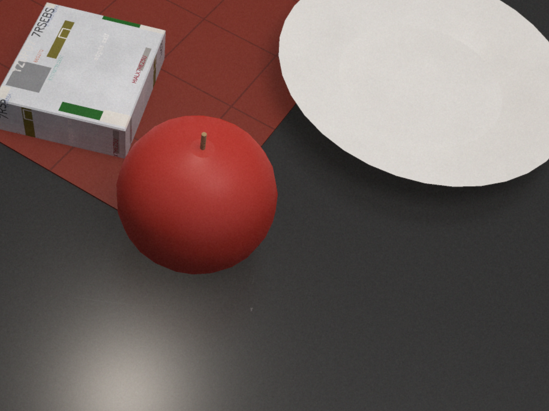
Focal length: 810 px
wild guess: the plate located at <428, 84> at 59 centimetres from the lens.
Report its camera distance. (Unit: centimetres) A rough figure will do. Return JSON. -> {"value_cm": 54}
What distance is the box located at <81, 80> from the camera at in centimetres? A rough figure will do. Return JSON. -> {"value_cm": 47}
